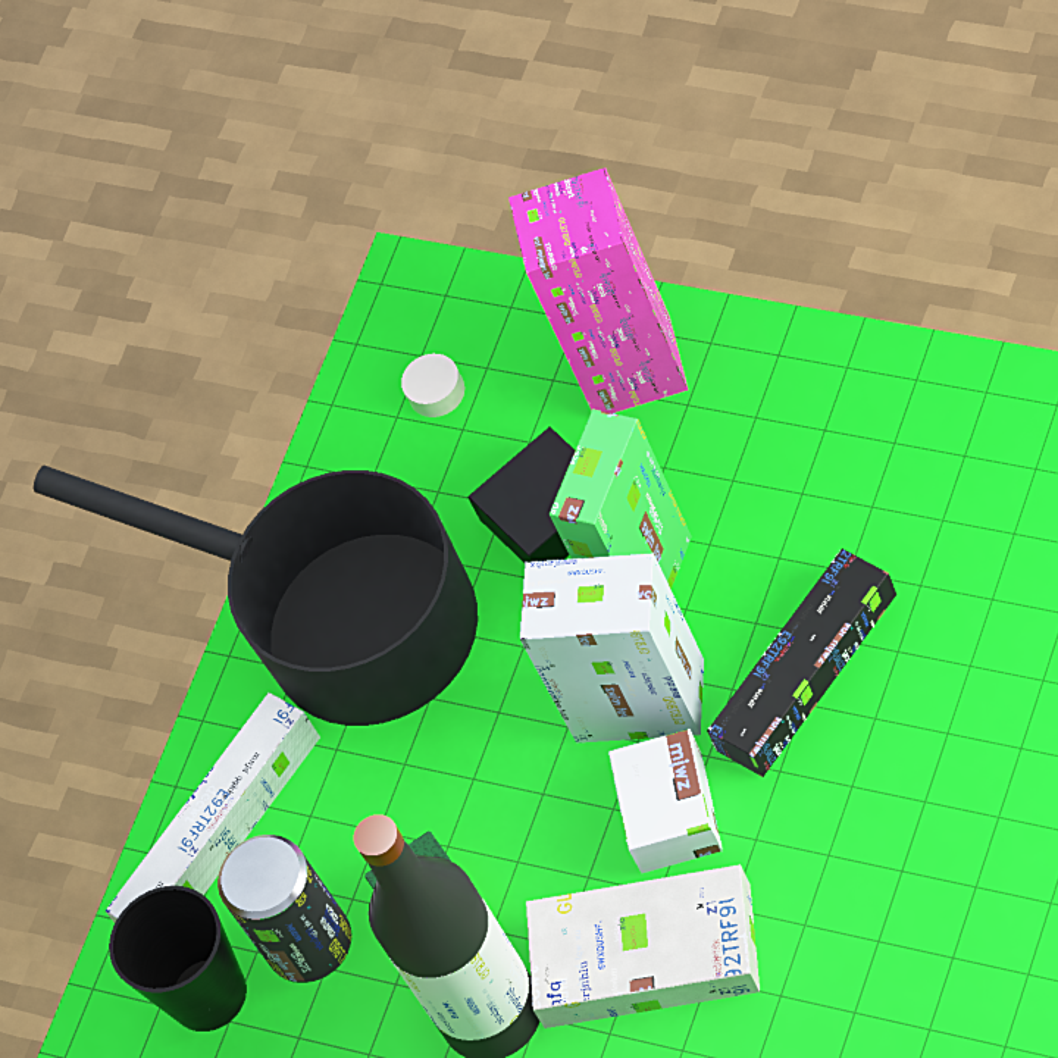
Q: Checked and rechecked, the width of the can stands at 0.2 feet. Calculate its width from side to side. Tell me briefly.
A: 0.2 feet
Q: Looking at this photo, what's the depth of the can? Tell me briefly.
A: 10.1 feet from the camera.
